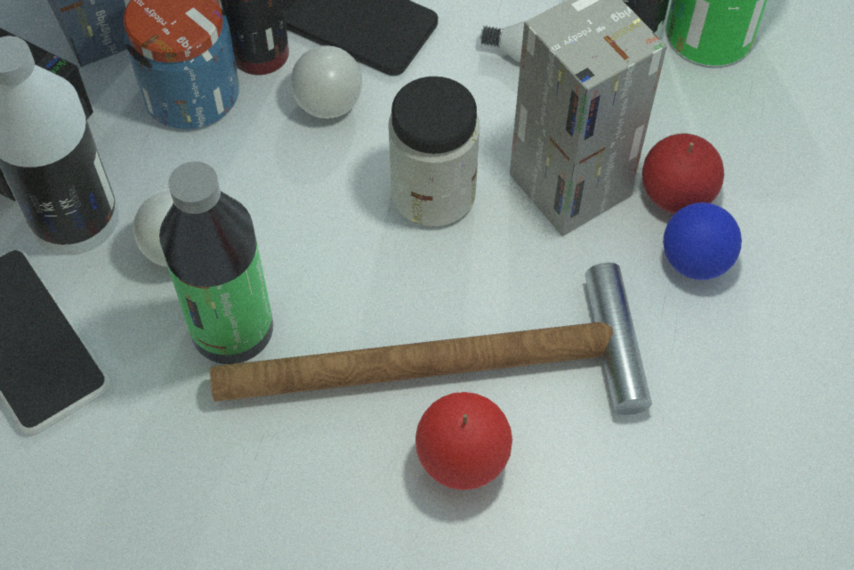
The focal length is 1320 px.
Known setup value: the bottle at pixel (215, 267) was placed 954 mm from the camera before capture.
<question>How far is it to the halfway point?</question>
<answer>477 mm.</answer>
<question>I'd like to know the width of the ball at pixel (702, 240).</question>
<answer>63 mm.</answer>
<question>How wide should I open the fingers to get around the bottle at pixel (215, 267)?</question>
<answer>67 mm.</answer>
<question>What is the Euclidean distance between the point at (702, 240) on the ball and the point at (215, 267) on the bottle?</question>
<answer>396 mm.</answer>
